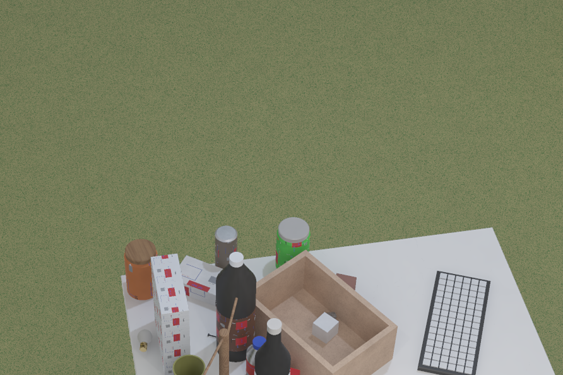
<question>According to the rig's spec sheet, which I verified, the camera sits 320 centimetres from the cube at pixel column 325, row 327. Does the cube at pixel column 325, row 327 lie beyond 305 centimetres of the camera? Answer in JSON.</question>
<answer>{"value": true}</answer>
